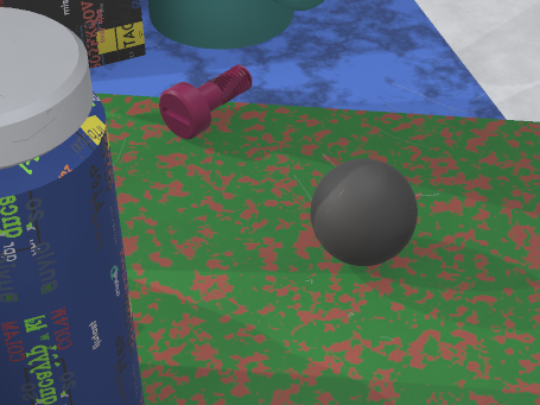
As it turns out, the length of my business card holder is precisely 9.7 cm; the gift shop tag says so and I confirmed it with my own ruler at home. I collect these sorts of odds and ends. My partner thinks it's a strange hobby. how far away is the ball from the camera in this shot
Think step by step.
Real size ≈ 3.8 cm
Opposite edges: (311, 212), (417, 212)
Size in pixels = 417 - 311 = 106 px
Focal length ≈ 1170 px
Distance = focal length × real size / size in pixels = 1170 × 3.8 / 106 = 41.9 cm
